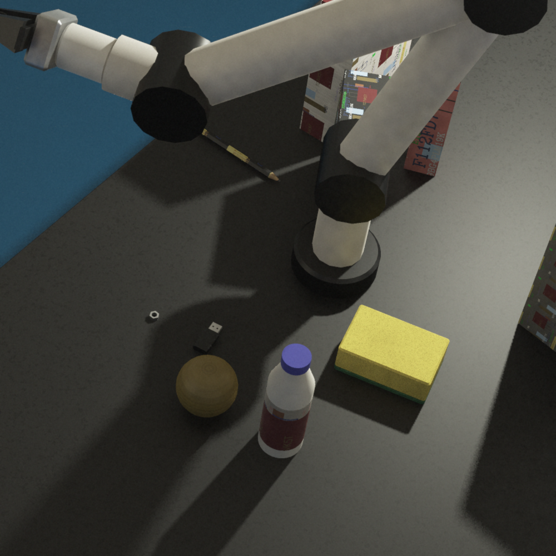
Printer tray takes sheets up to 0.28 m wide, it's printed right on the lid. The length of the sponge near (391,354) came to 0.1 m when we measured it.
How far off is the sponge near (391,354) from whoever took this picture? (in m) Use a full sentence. The range from the camera to the sponge near (391,354) is 1.53 m.
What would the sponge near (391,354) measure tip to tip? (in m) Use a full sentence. The true length of the sponge near (391,354), not its pixel size, is 0.1 m.
